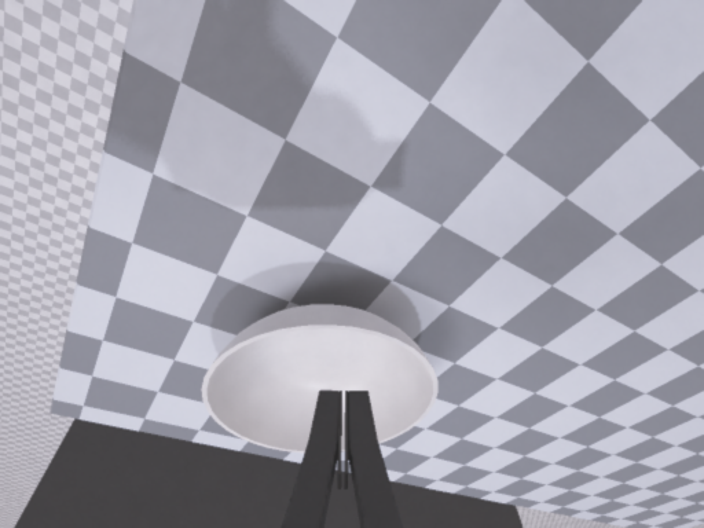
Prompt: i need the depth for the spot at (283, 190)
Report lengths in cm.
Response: Its depth is about 20 centimetres.

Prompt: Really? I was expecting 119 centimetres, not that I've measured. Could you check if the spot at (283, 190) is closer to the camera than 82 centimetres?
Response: yes

